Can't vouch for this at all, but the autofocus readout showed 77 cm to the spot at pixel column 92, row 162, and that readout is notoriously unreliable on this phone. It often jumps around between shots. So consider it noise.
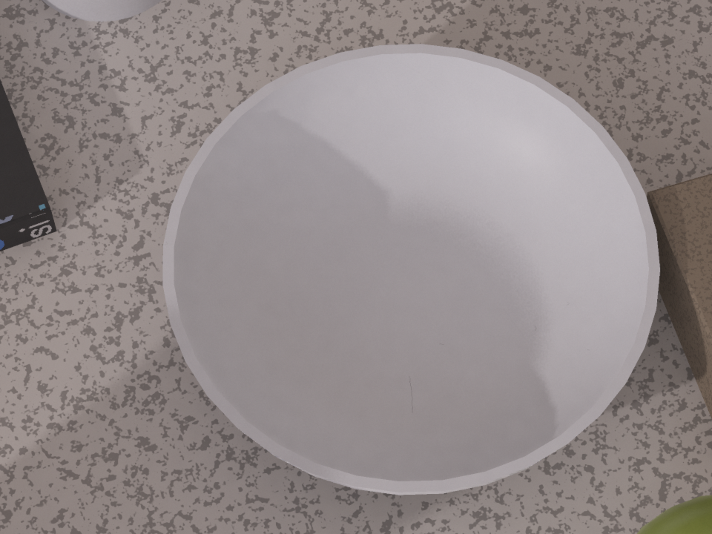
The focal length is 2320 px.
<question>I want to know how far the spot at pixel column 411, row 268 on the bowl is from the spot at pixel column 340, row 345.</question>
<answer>Approximately 3.1 cm</answer>
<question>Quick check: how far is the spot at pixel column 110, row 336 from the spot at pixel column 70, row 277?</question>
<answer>Approximately 2.2 cm</answer>
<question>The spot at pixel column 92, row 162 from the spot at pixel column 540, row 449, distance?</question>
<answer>Approximately 16.6 cm</answer>
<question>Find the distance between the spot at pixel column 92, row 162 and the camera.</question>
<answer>Approximately 68 cm</answer>
